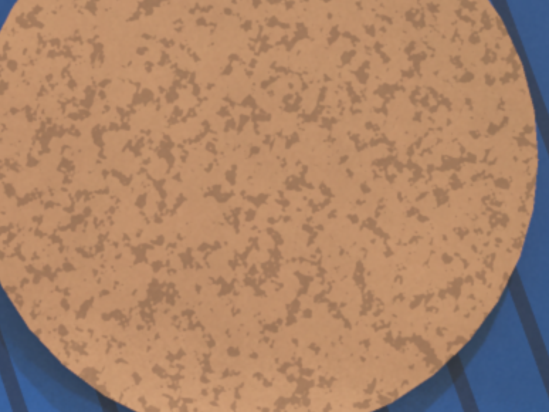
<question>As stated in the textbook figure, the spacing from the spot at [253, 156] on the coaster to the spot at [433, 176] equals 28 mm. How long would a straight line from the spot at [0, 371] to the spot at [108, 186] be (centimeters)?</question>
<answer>Straight line: 3.3 cm.</answer>
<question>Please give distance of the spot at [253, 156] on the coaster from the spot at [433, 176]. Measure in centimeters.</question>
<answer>It comes to 2.8 cm.</answer>
